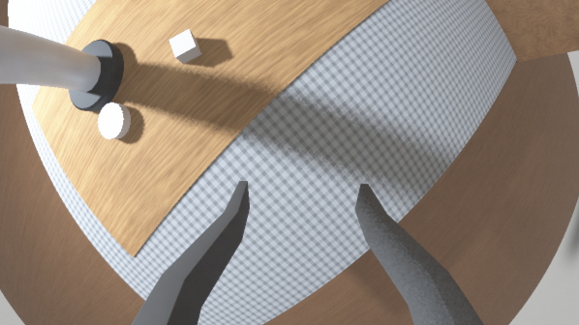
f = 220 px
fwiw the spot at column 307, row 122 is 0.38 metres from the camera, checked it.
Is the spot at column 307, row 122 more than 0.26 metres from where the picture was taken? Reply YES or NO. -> YES
